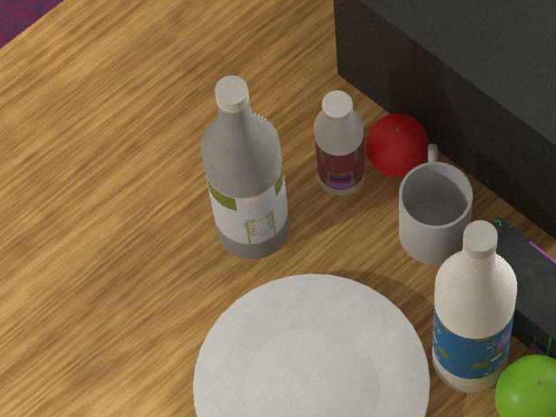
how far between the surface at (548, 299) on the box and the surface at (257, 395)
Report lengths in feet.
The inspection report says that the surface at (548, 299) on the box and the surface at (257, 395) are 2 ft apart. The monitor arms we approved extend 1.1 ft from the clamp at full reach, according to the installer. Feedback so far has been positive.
2 ft

